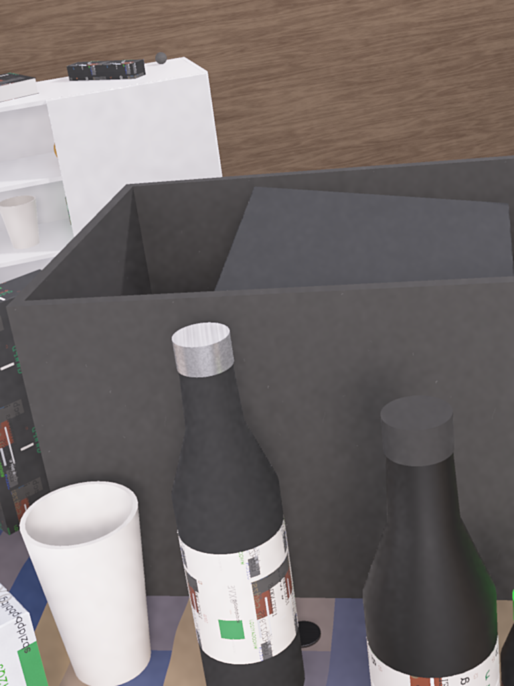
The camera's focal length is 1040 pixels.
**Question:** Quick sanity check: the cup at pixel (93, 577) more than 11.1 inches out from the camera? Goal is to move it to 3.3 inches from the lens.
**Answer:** yes

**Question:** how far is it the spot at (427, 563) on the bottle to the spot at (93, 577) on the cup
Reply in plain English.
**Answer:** My estimate is 9.1 inches.

